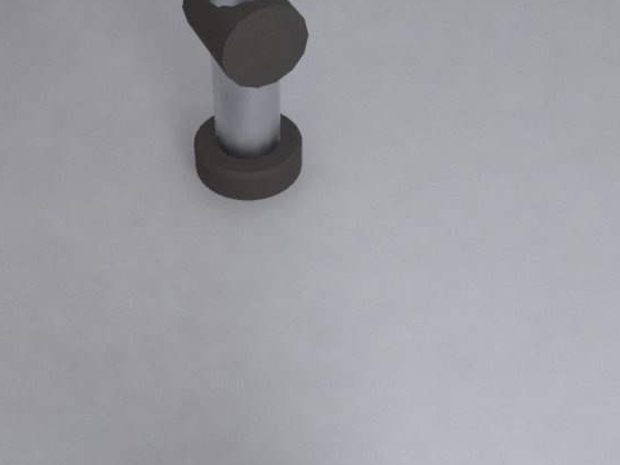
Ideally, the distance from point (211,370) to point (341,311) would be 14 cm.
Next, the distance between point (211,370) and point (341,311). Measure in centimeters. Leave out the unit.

11.9

